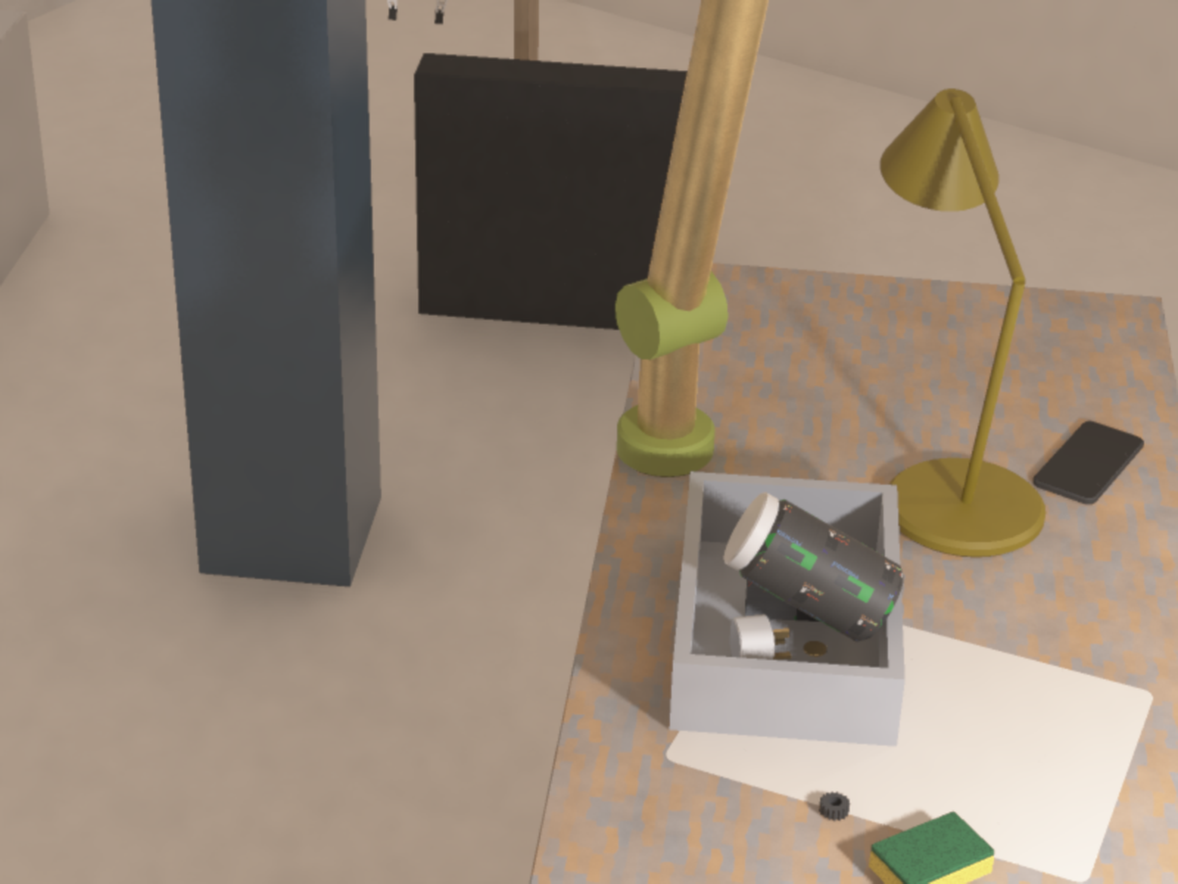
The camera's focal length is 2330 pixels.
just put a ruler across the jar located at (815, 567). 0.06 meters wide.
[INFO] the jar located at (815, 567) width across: 0.06 meters
